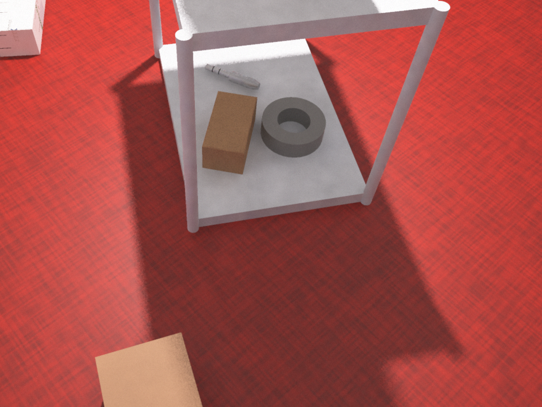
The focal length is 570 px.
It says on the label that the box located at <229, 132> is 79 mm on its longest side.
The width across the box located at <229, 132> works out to 41 mm.
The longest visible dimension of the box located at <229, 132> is 79 mm.
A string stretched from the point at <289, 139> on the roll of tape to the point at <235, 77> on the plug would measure 108 mm.
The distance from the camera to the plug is 608 mm.
